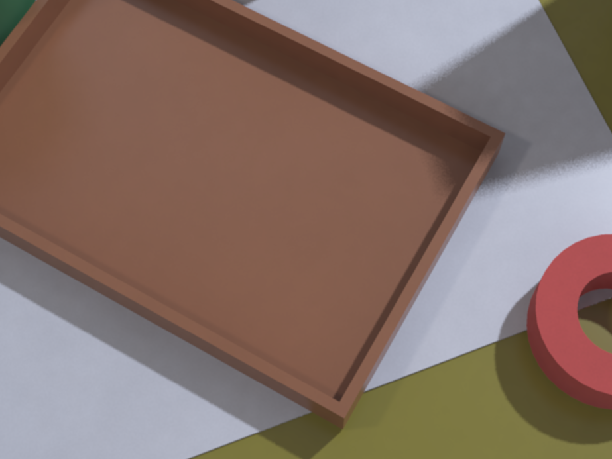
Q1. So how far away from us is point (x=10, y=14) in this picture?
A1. 0.471 m

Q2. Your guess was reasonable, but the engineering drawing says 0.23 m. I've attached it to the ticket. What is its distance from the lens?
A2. 0.23 m

